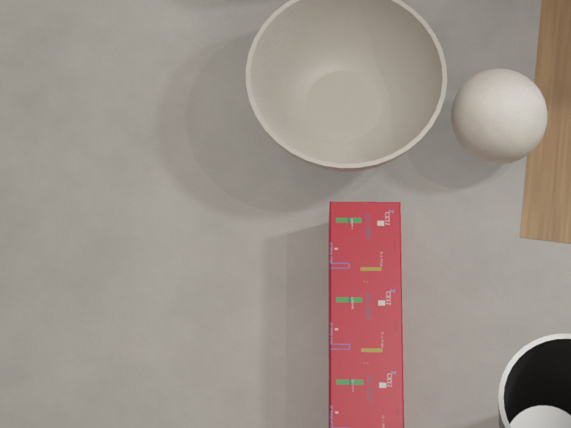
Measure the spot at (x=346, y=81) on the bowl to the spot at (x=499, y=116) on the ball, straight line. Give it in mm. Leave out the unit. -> 122
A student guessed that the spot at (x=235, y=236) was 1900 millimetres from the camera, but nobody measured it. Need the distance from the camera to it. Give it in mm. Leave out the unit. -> 1237
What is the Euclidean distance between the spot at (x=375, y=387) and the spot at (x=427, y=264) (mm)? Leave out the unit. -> 109
